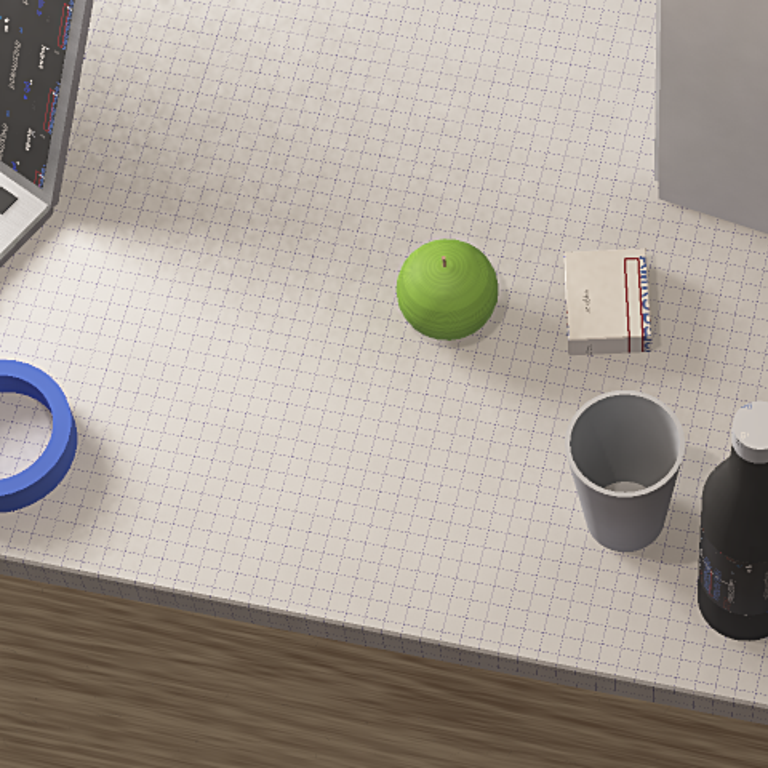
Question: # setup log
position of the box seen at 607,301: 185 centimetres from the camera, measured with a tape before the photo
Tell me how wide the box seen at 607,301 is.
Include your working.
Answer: Distance = 185.0 cm (as stated)
Edge pixels: (567, 303), (649, 300)
Size in the image = sqrt((649 - 567)**2 + (303 - 300)**2) = 82 px
Focal length ~ 2860 px
Physical size = distance * size in the image / focal length = 185.0 * 82 / 2860 = 5.3 cm
